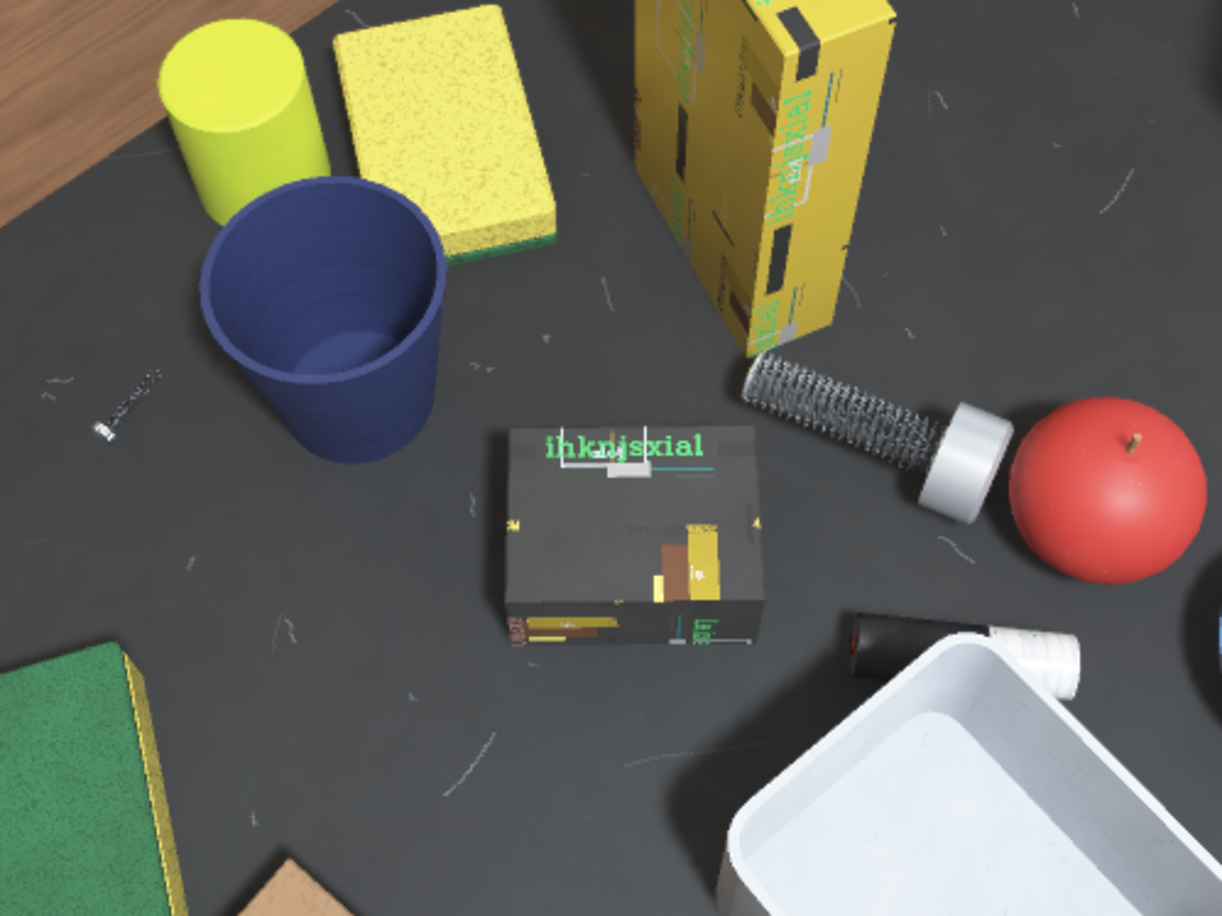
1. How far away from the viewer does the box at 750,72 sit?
approximately 484 millimeters
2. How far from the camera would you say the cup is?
approximately 596 millimeters
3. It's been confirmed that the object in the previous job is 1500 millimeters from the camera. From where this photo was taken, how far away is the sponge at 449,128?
approximately 628 millimeters
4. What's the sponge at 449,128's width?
approximately 66 millimeters
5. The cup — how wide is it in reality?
approximately 76 millimeters
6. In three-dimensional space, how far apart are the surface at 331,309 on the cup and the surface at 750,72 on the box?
approximately 191 millimeters
